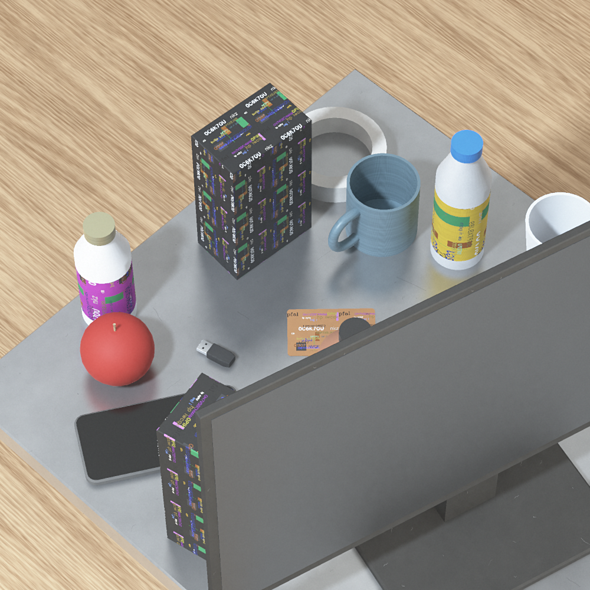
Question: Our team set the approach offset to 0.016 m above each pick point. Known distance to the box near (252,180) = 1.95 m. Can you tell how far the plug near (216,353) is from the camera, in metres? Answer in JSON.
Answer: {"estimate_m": 2}

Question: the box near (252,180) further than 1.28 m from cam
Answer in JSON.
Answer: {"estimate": true}

